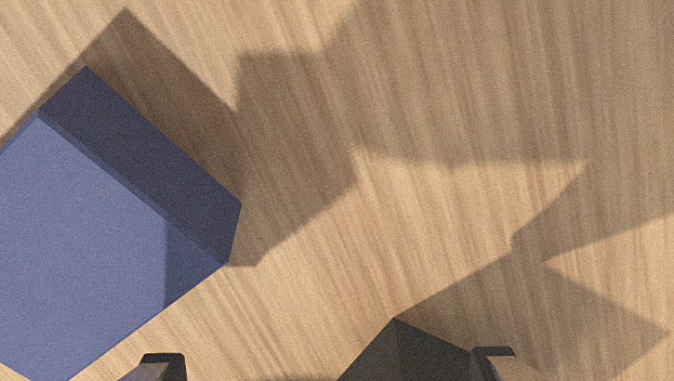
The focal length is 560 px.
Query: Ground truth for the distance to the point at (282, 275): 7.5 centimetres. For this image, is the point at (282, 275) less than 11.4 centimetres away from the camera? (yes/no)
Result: yes
